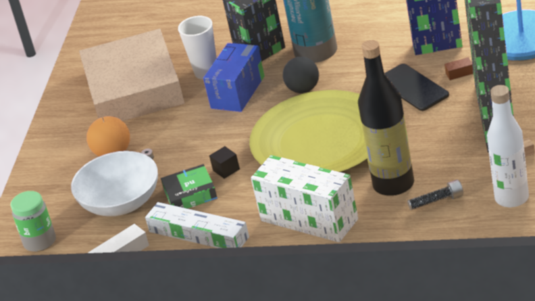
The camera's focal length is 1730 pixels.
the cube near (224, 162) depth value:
3.15 m
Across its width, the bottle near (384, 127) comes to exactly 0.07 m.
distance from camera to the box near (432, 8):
3.14 m
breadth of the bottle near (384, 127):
0.07 m
